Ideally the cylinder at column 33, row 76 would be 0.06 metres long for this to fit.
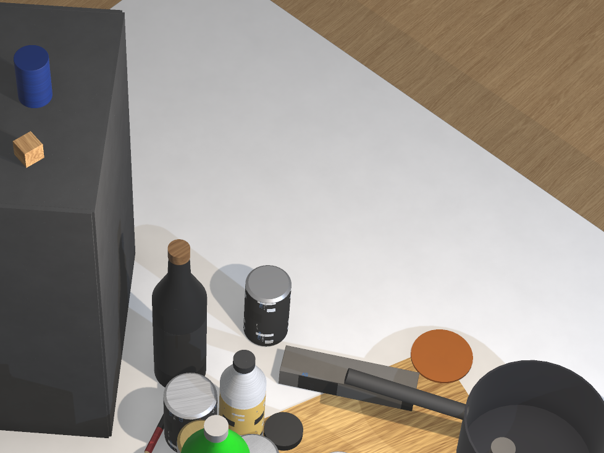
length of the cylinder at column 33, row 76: 0.08 metres
